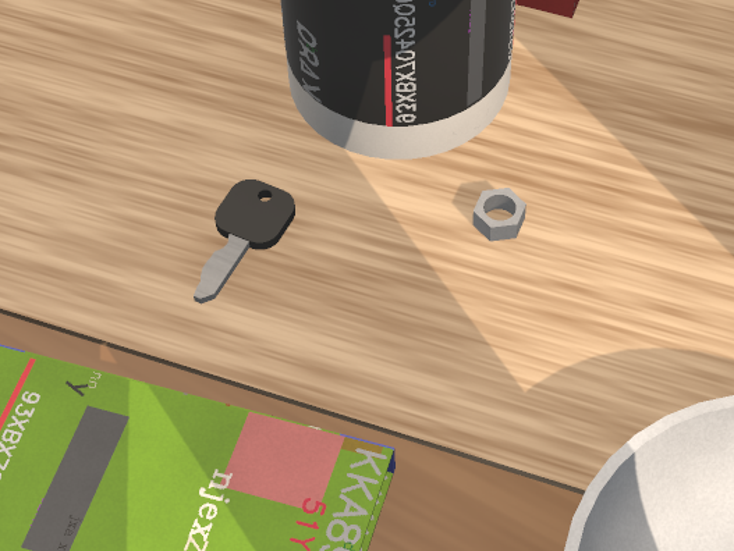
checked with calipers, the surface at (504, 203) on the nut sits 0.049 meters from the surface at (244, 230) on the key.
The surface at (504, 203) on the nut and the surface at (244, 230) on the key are 0.049 meters apart.
